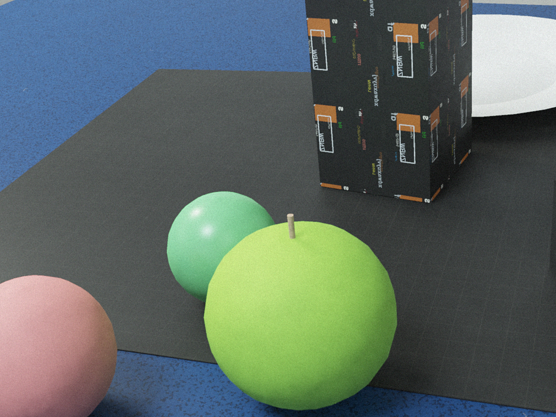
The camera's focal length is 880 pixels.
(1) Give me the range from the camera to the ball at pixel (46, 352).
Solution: 33.8 cm.
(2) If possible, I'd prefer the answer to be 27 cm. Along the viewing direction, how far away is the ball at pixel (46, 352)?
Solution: 33.8 cm.
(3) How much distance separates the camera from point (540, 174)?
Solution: 54 cm.
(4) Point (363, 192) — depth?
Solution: 54 cm.
